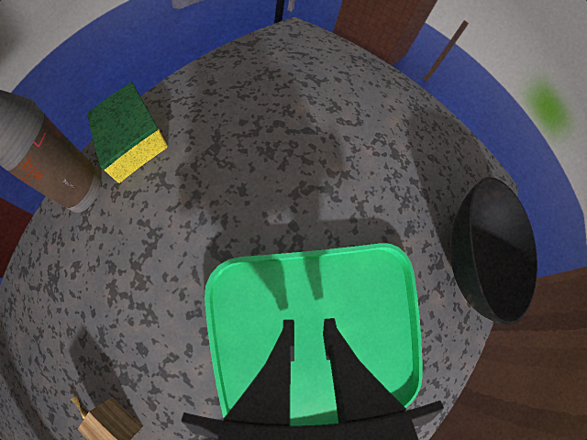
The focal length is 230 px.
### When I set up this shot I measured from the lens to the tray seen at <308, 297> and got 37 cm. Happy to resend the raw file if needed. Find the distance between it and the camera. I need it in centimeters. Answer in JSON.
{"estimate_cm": 37}

